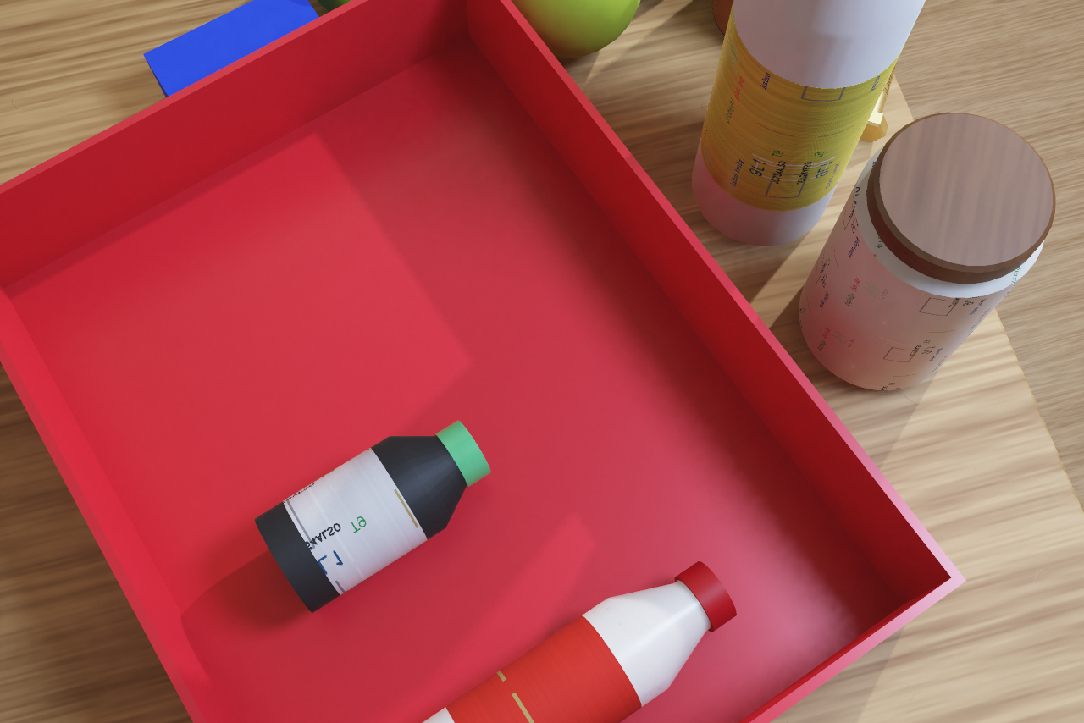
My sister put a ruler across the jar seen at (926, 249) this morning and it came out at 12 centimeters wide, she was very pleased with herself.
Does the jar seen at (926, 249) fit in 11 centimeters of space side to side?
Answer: no
